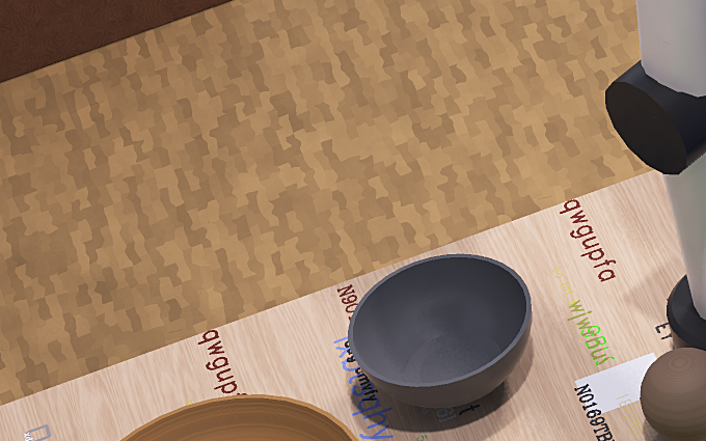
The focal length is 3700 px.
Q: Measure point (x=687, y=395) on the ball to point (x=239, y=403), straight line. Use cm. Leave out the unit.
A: 28
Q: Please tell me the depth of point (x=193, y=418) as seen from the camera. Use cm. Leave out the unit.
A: 226
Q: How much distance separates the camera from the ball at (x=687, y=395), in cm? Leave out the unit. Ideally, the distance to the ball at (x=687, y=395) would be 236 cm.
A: 216
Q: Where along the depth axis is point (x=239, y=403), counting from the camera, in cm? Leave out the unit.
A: 226
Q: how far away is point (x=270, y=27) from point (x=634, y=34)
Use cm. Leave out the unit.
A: 40
